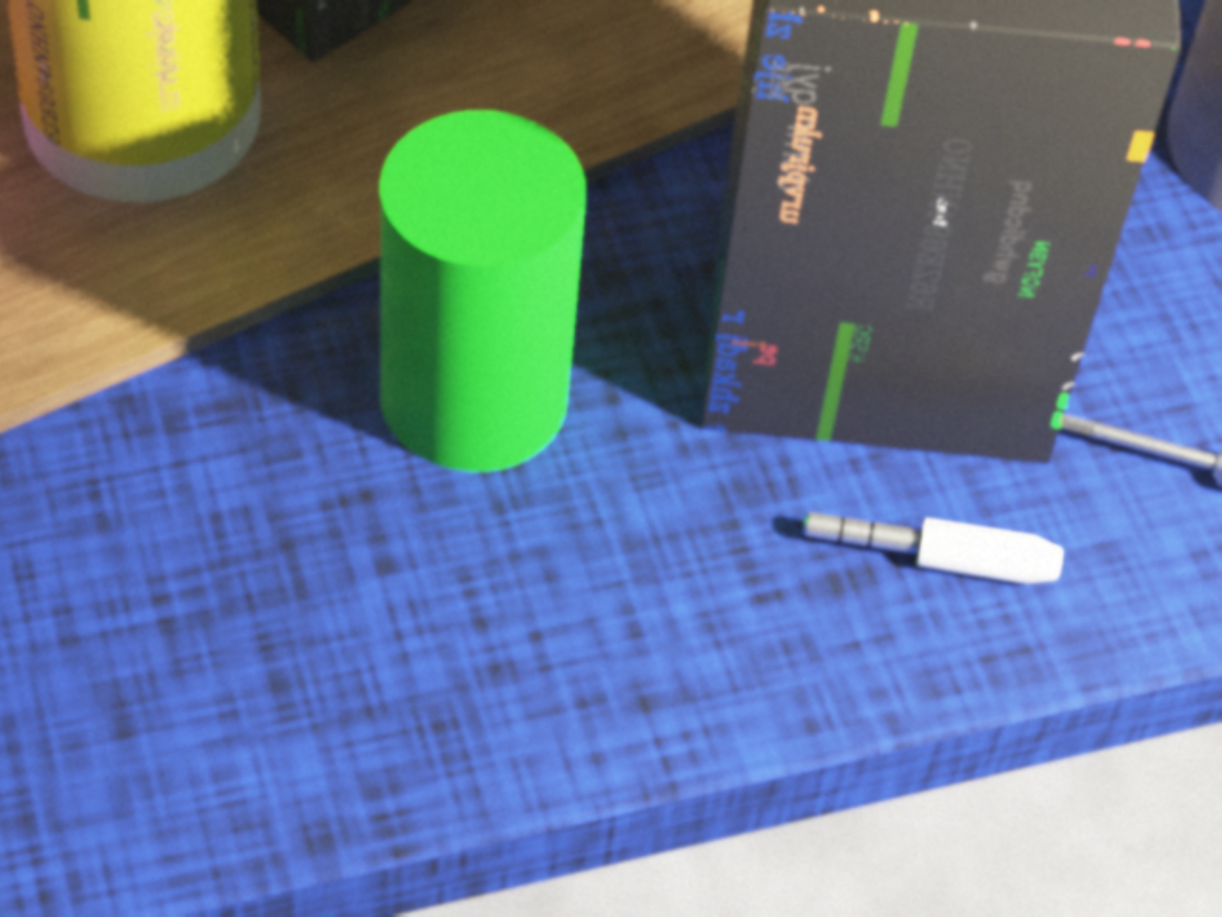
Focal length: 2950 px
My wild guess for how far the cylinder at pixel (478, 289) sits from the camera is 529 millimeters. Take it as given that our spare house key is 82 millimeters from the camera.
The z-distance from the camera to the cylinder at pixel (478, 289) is 709 millimeters.
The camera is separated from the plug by 744 millimeters.
